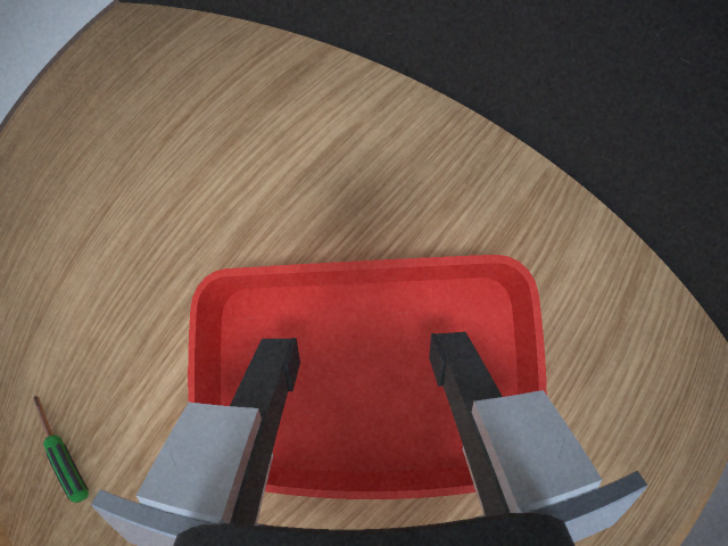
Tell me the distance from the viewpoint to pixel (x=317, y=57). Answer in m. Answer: 0.222 m
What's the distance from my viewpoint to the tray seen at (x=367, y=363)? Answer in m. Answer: 0.155 m
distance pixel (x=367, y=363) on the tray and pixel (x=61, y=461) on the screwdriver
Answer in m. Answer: 0.253 m
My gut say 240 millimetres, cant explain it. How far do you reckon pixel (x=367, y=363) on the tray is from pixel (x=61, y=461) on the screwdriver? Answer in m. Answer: 0.253 m
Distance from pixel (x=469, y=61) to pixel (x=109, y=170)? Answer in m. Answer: 0.301 m
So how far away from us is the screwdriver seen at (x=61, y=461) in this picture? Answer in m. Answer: 0.137 m
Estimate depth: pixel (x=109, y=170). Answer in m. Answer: 0.216 m
